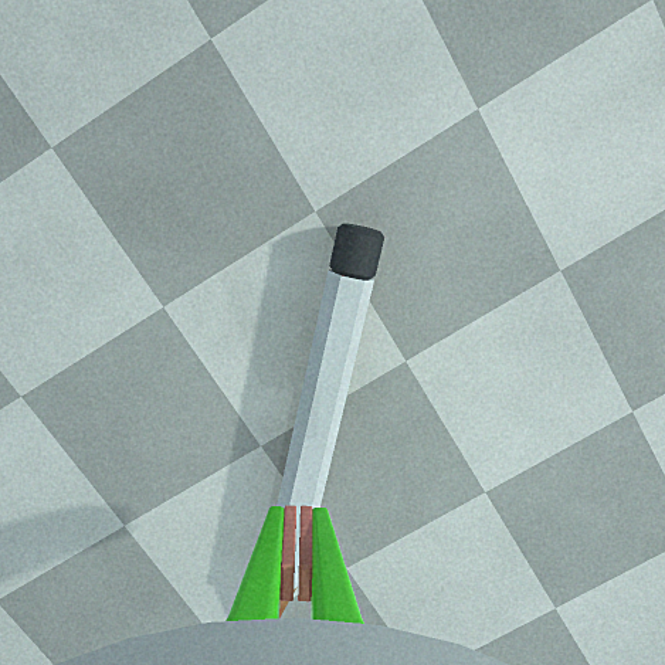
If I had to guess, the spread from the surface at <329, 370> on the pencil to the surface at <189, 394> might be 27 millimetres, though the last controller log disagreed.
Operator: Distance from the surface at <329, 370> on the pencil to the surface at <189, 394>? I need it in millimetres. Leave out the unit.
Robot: 35
